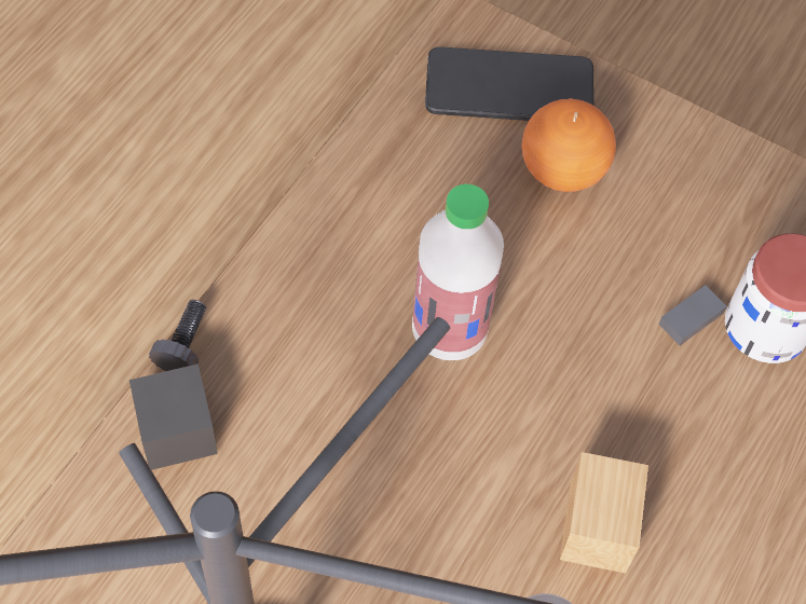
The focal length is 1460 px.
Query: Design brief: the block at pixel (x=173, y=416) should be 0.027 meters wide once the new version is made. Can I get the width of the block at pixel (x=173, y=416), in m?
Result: roughly 0.052 meters
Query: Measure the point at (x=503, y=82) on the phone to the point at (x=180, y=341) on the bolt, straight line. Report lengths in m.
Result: roughly 0.384 meters
